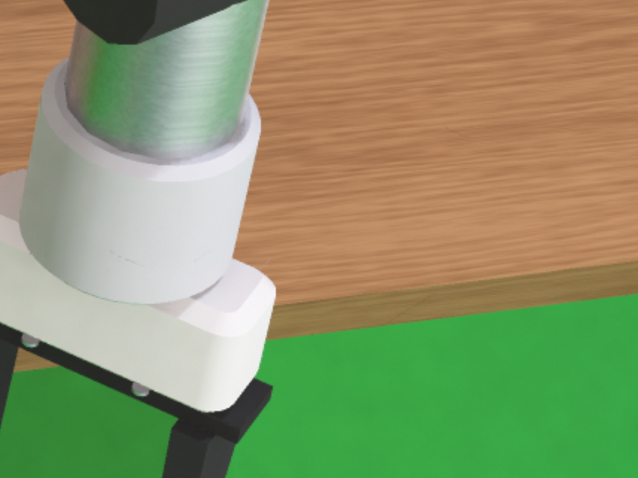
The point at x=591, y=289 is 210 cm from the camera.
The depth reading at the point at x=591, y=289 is 210 cm.
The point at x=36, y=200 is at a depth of 152.5 cm.
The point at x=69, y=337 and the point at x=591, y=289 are 57.5 cm apart.
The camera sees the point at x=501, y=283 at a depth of 206.9 cm.
